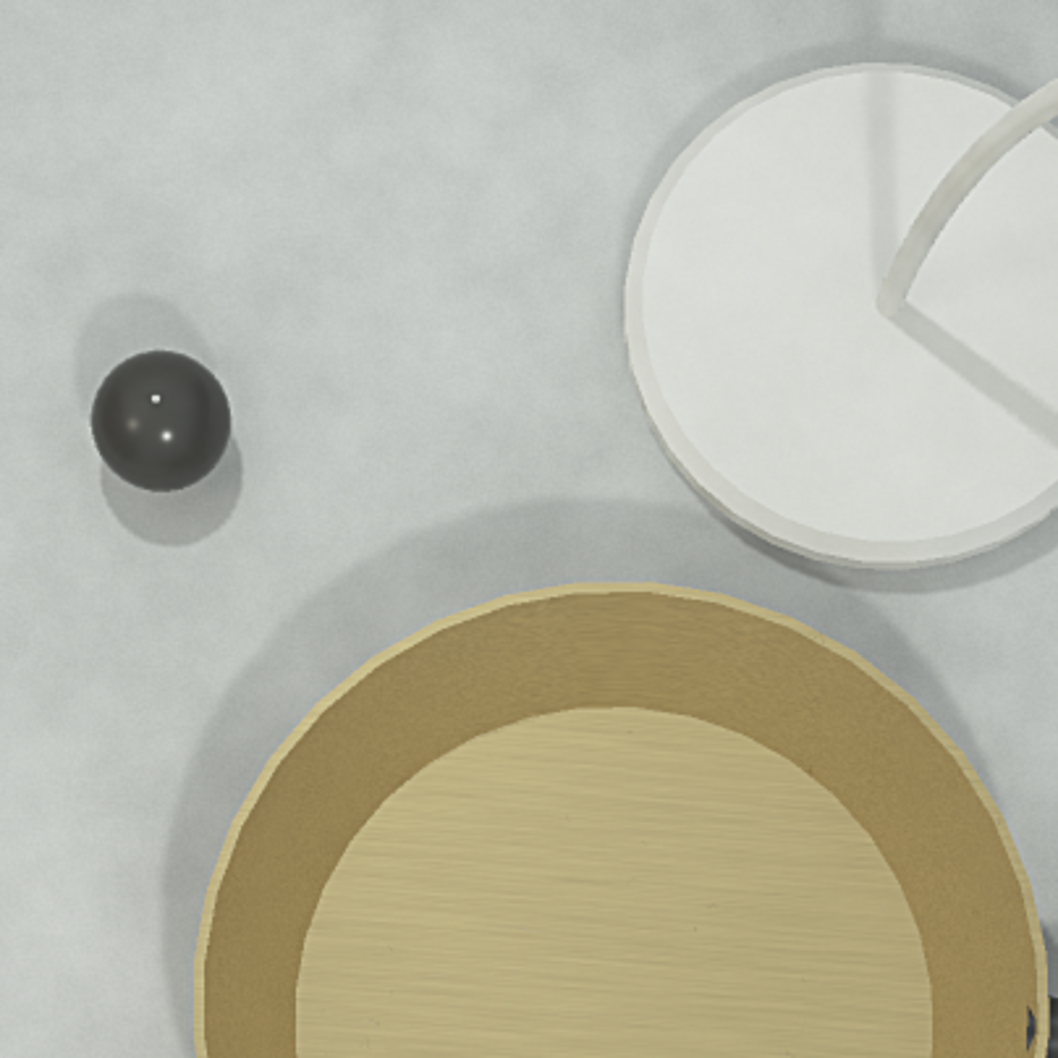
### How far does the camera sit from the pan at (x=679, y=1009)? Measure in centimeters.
103.6 cm.

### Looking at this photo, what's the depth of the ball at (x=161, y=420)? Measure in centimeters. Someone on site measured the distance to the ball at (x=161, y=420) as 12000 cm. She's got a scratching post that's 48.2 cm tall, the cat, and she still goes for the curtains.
About 102.7 cm, going by the photo. Is 12000 cm a typo?

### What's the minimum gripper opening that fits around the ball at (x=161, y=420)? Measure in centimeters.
3.9 cm.

